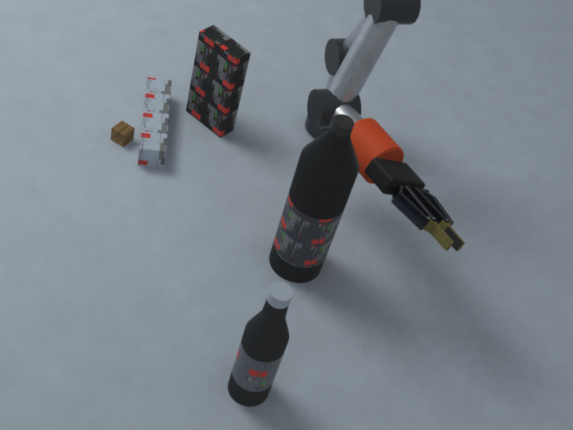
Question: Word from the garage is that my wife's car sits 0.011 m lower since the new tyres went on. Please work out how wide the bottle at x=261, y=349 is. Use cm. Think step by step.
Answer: Distance ≈ 114.4 cm
Opposite edges: (242, 336), (284, 350)
Span in the image = sqrt((284 - 242)^2 + (350 - 336)^2) = 44 px
Focal length ≈ 880 px
Real span = distance * span in the image / focal length = 114.4 * 44 / 880 = 5.7 cm
